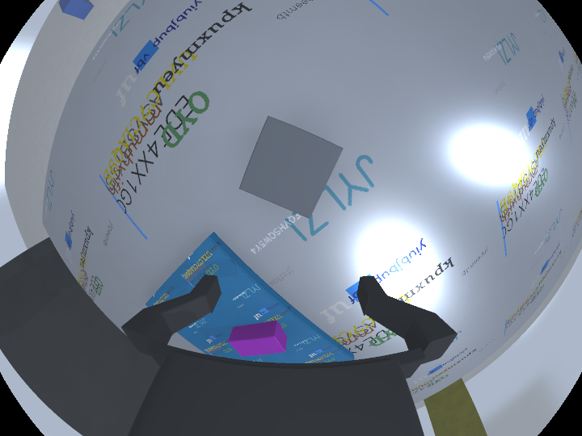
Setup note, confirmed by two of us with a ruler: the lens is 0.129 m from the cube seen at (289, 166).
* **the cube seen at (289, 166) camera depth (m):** 0.129
